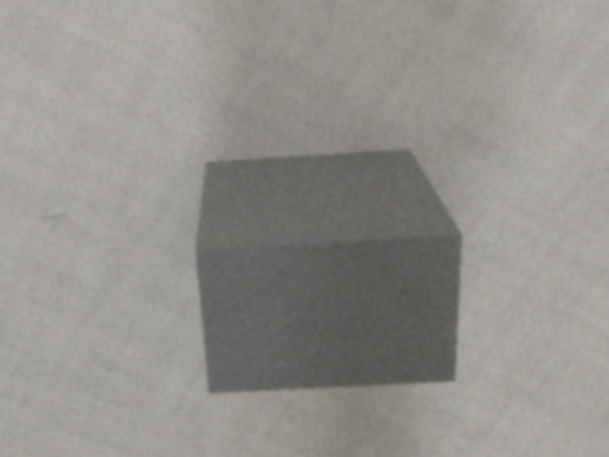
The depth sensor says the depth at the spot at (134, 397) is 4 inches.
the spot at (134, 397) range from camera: 4 inches
